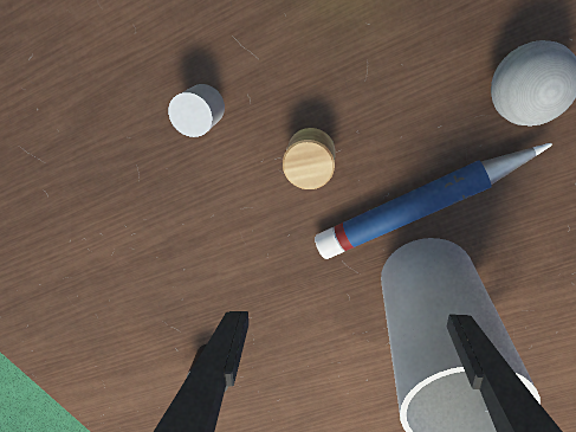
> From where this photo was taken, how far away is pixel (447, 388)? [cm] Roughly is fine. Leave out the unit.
22
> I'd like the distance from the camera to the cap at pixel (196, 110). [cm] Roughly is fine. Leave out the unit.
21
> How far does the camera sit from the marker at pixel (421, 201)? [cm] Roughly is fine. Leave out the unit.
23
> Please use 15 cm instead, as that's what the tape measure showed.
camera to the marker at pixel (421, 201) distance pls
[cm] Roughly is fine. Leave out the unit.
15
